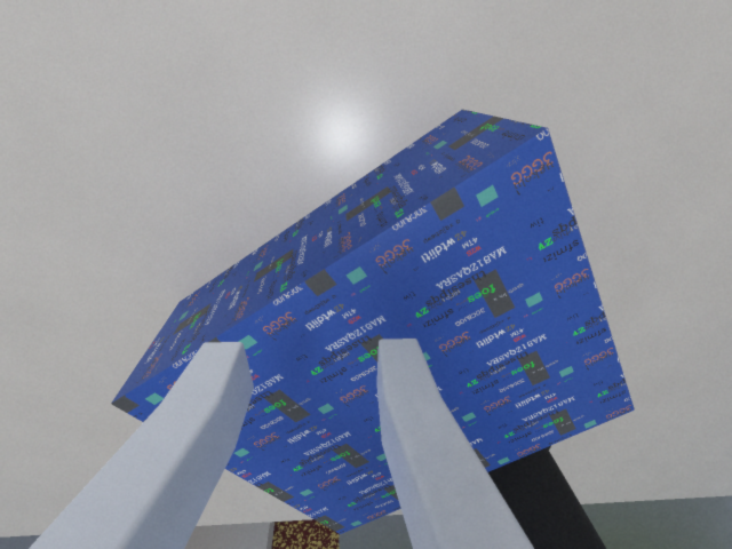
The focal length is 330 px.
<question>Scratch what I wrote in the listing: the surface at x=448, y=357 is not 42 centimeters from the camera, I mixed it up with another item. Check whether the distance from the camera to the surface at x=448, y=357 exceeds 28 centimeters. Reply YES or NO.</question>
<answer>NO</answer>
